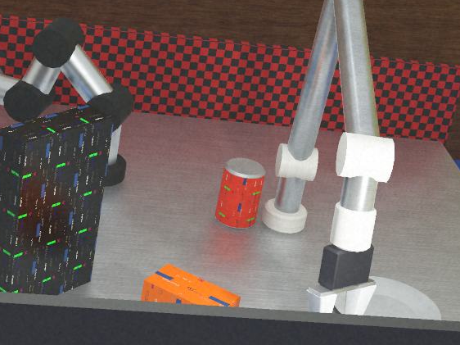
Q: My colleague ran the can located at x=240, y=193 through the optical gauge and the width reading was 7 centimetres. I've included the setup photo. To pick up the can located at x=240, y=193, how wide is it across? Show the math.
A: Actual span = 7.0 cm, as given
Answer: 7.0 cm
